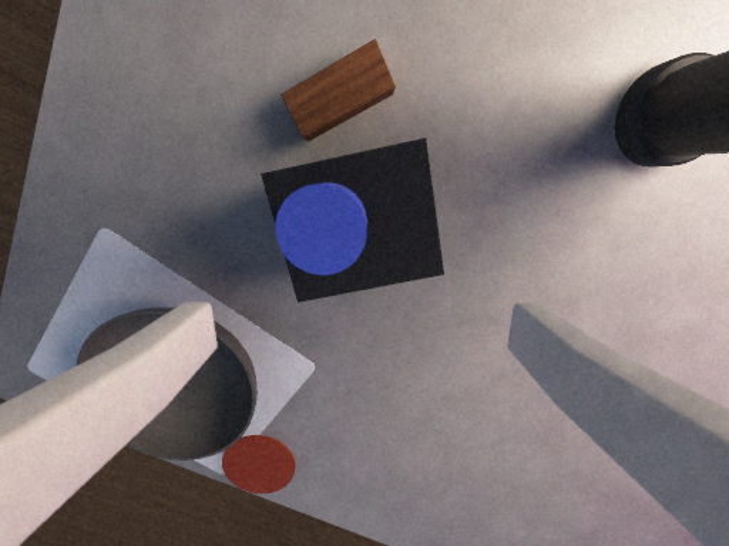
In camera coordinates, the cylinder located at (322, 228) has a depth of 182 millimeters.
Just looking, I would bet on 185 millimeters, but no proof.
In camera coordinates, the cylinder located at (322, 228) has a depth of 182 millimeters.
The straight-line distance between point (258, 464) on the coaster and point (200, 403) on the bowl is 116 millimeters.
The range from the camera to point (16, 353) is 364 millimeters.
